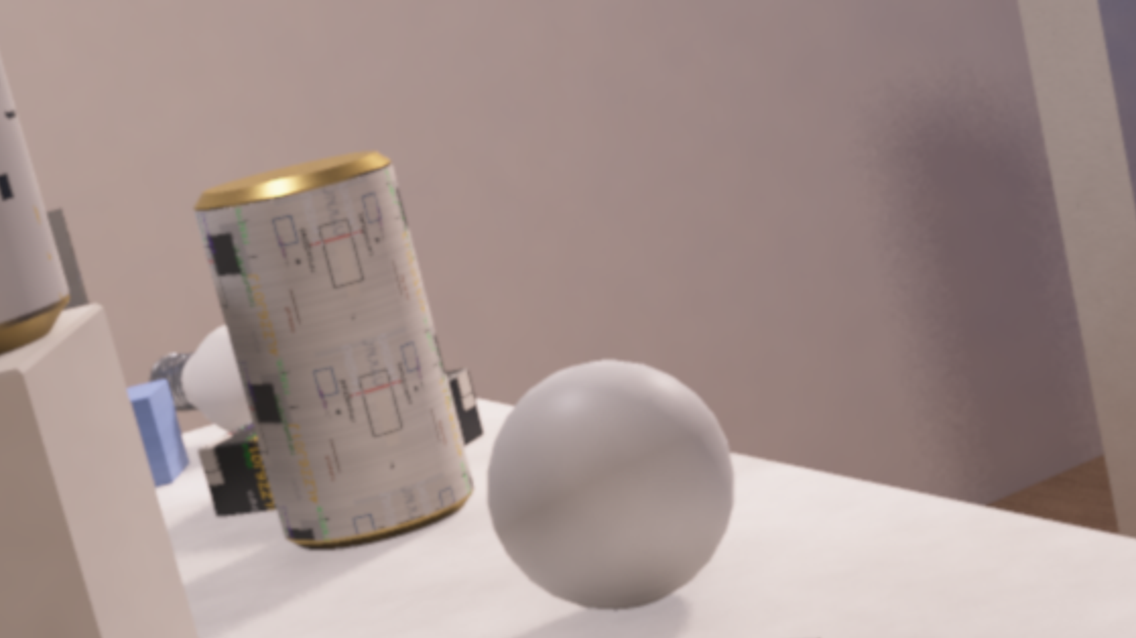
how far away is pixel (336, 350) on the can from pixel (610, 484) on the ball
approx. 0.194 m
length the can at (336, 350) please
approx. 0.124 m
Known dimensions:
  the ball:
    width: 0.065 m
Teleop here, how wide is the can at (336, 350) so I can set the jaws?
approx. 0.065 m
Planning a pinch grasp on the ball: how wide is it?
0.065 m
